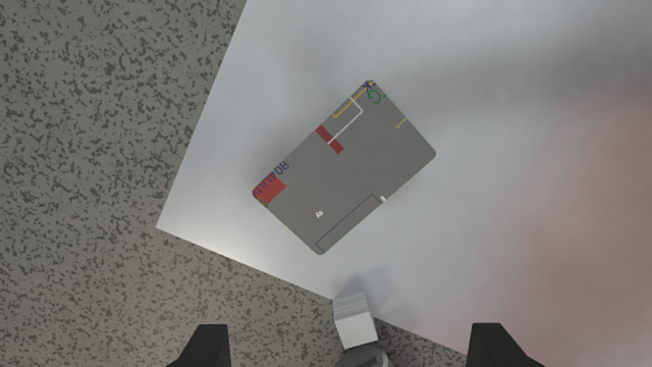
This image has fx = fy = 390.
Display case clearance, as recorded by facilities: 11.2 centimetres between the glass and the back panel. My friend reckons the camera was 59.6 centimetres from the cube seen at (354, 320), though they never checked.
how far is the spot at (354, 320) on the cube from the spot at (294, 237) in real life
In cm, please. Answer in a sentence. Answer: A straight line from the spot at (354, 320) on the cube to the spot at (294, 237) would be 5.6 centimetres long.
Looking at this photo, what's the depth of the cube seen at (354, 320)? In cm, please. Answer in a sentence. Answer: Measured from the camera, the cube seen at (354, 320) is 21 centimetres away.
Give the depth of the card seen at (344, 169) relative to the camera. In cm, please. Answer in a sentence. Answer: In camera coordinates, the card seen at (344, 169) has a depth of 20.2 centimetres.
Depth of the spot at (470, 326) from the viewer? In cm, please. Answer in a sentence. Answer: The z-distance from the camera to the spot at (470, 326) is 23.8 centimetres.
